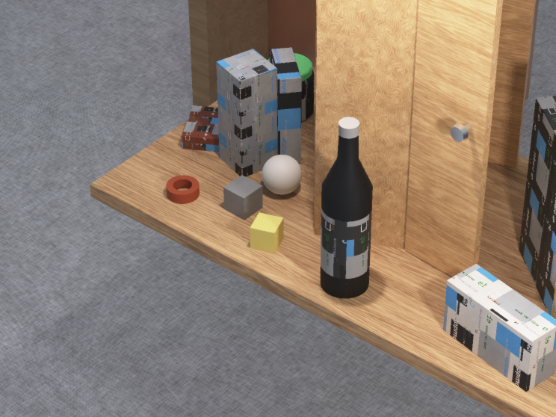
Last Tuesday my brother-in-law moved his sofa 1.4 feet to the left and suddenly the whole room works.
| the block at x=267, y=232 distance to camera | 8.1 feet. |
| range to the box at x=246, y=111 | 8.5 feet. |
